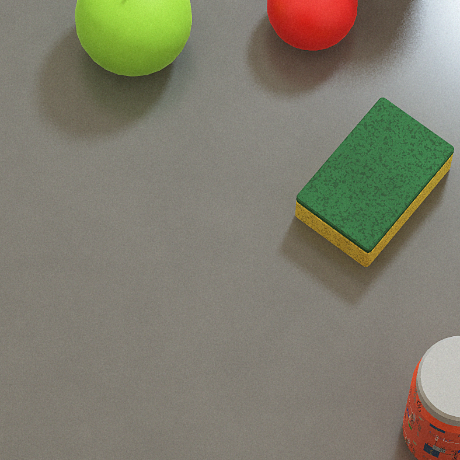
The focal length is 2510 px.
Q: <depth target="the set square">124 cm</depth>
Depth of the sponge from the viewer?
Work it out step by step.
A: Physical span: about 10.3 cm
Edge pixels: (326, 238), (421, 124)
Apparent span = sqrt((421 - 326)^2 + (238 - 124)^2) = 148 px
Depth = focal length * physical span / apparent span = 2510 * 10.3 / 148 = 174.7 cm
